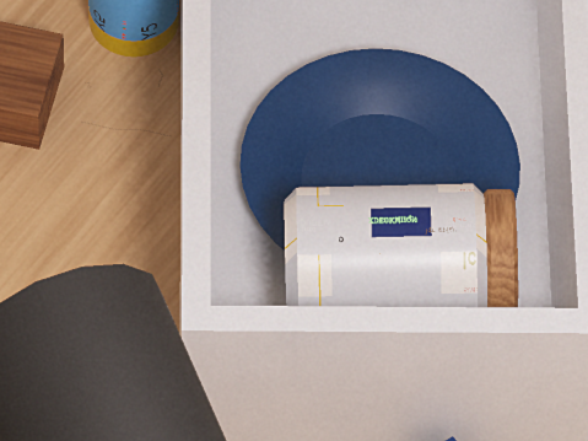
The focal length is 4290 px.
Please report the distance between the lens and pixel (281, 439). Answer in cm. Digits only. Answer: 210
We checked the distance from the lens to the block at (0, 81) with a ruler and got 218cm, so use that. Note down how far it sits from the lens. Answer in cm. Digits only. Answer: 218
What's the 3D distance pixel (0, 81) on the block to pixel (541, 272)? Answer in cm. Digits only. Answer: 29
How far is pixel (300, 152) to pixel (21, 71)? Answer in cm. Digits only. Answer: 15
